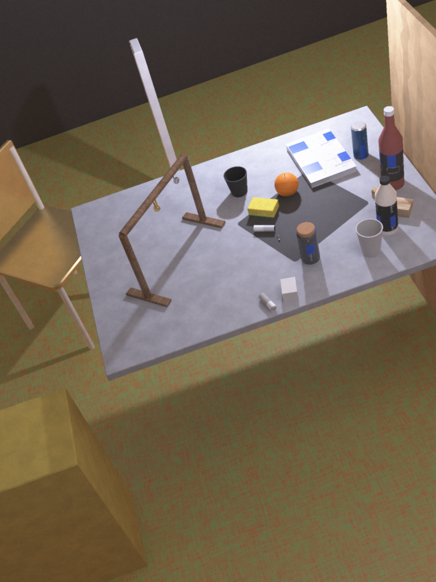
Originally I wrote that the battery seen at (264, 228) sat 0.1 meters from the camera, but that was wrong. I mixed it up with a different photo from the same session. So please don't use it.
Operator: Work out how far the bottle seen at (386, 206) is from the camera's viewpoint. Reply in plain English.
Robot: Approximately 2.3 meters.
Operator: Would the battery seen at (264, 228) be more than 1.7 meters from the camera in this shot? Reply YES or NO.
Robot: YES
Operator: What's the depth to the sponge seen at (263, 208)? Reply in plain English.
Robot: Looks like 2.6 meters.
